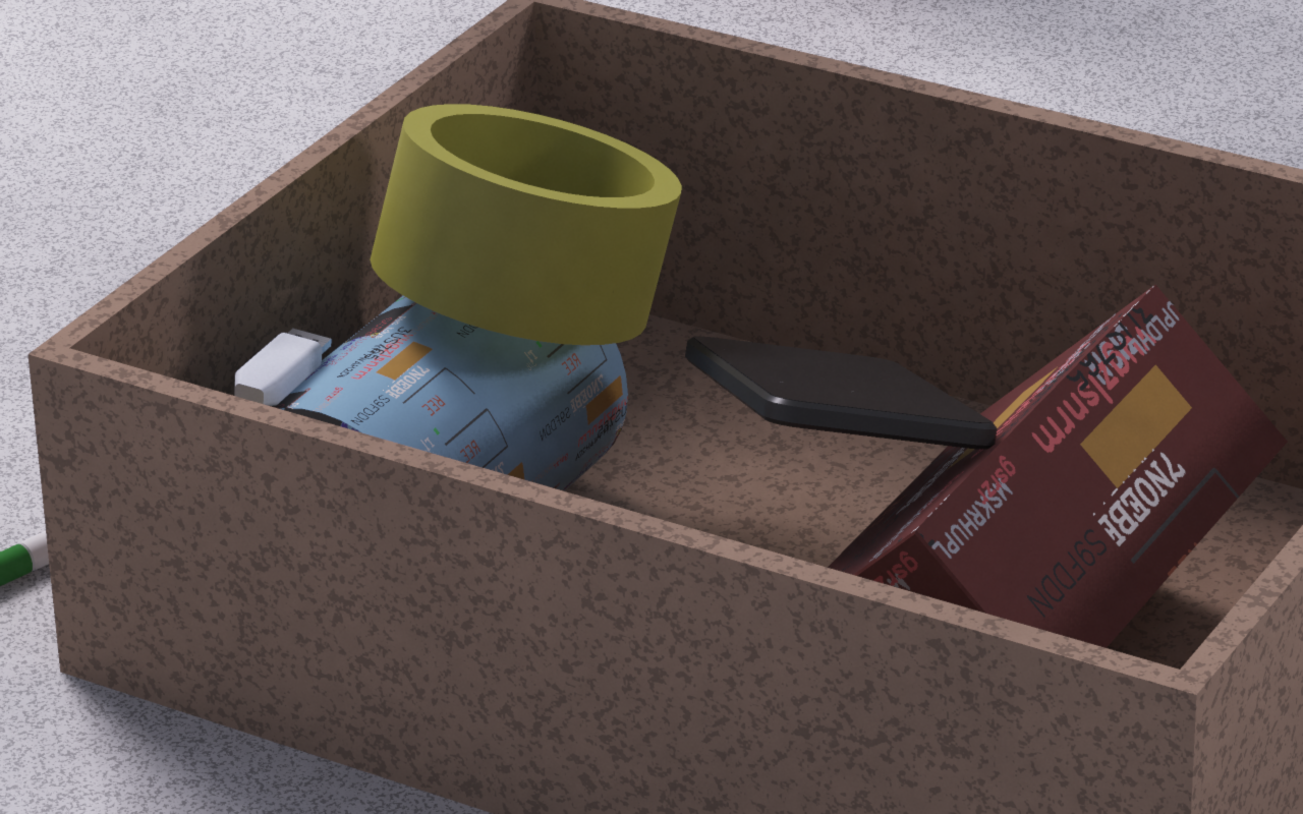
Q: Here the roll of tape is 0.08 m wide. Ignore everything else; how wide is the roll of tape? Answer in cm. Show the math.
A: Physical size = 8.0 cm, as given
No estimate is needed, so the answer is 8.0 cm.
